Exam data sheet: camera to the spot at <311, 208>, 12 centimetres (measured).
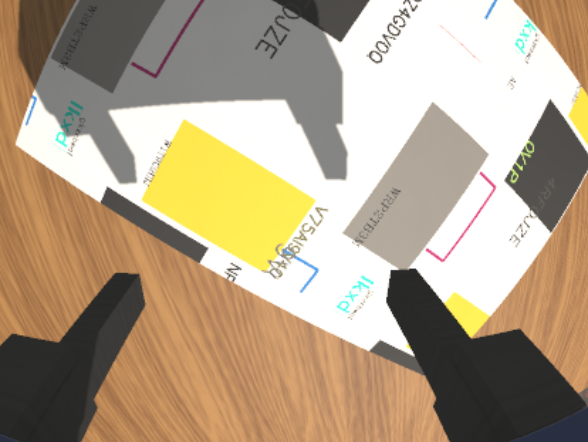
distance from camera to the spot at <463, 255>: 13.1 centimetres
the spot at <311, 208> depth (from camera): 12 centimetres
